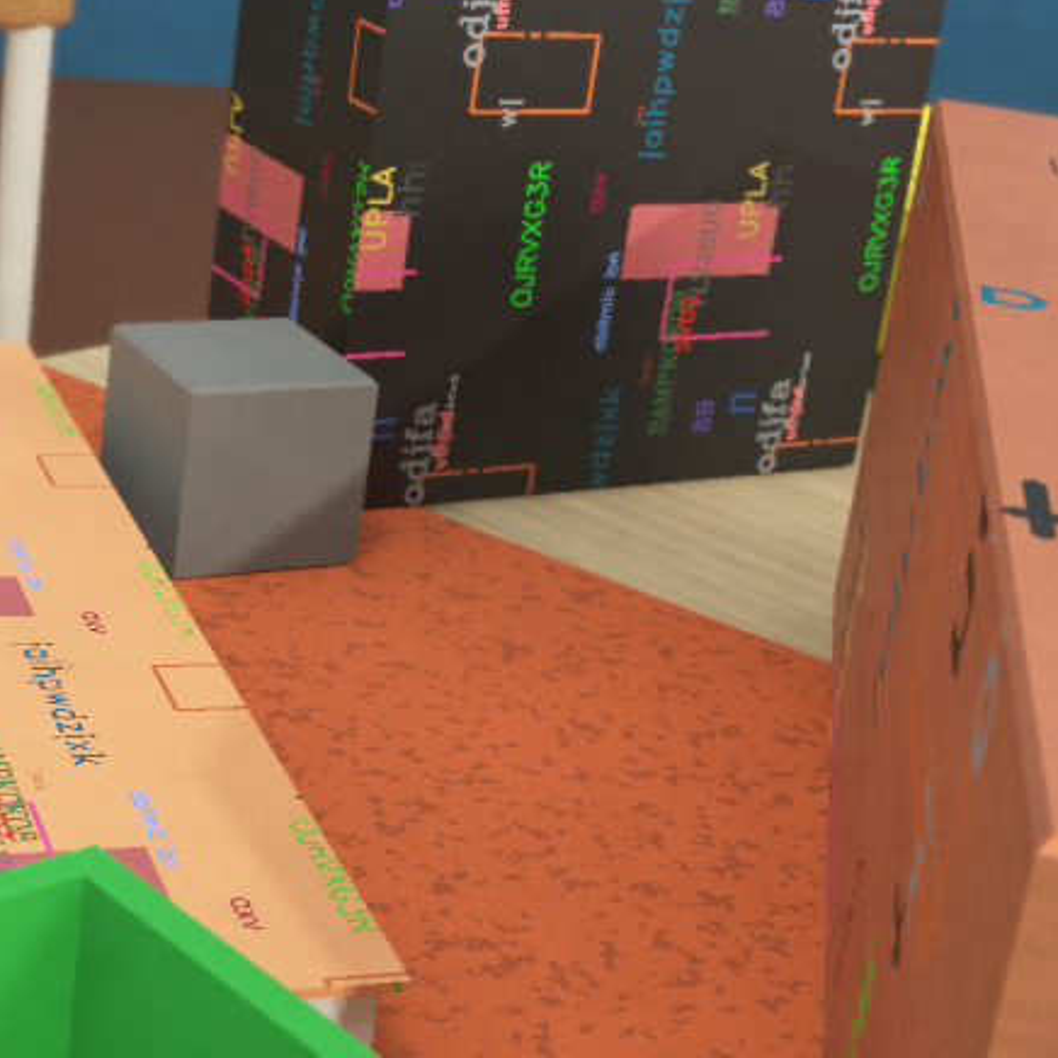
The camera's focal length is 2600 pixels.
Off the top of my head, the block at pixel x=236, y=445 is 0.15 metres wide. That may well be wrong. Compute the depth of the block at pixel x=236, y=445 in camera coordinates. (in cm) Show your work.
True size ≈ 3.4 cm
Endpoints: (103, 448), (370, 448)
Apparent size = 370 - 103 = 267 px
Depth = focal length · true size / apparent size = 2600 · 3.4 / 267 = 33.1 cm
